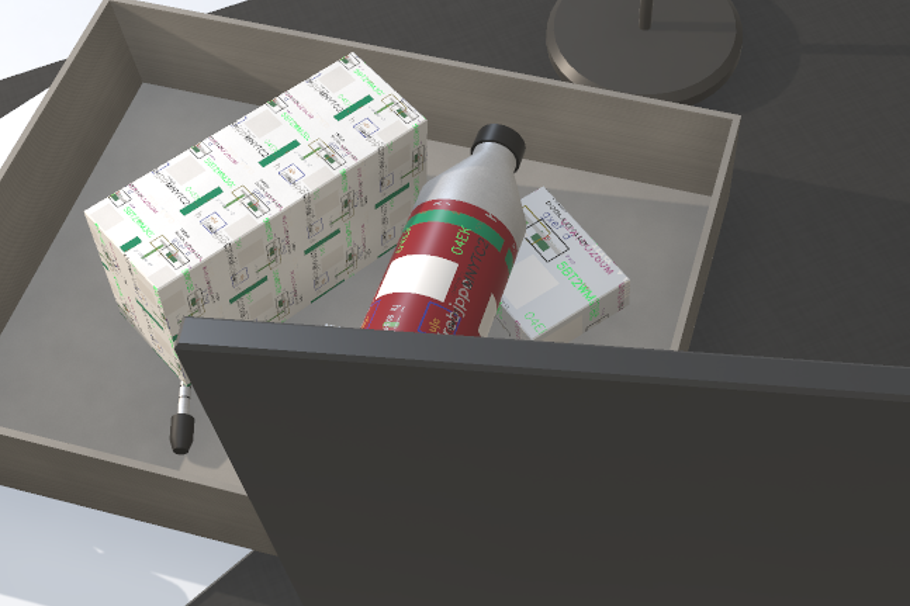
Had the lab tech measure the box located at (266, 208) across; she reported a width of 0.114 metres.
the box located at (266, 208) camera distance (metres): 0.695
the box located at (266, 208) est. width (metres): 0.114
